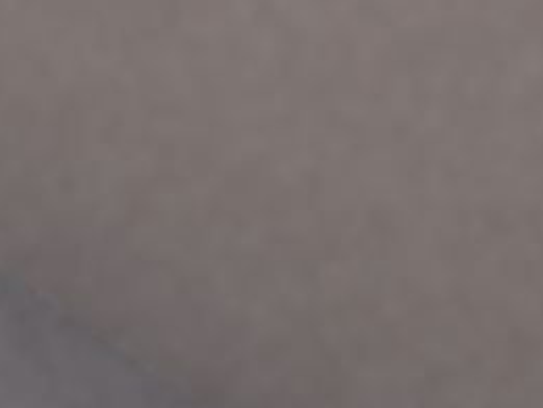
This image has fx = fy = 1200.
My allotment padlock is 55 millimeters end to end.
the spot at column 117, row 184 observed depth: 243 millimeters.
